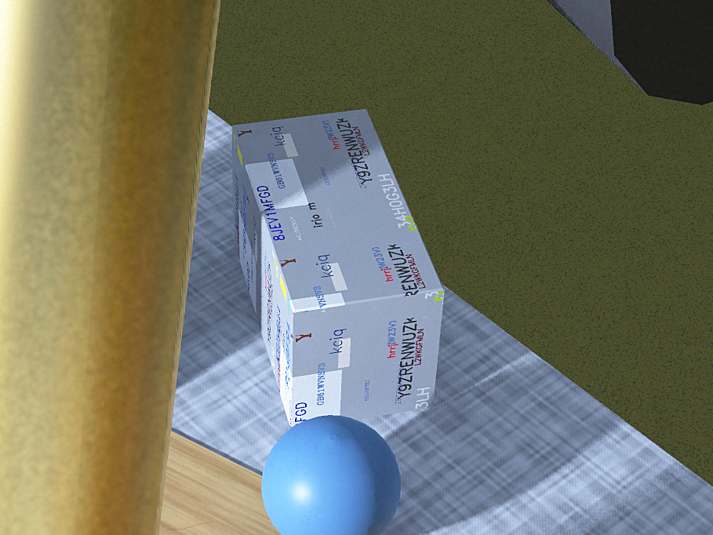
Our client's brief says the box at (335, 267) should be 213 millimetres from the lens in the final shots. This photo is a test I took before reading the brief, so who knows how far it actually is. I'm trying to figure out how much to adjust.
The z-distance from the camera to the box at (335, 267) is 712 millimetres.
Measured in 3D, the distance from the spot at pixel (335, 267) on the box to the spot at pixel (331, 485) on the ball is 104 millimetres.
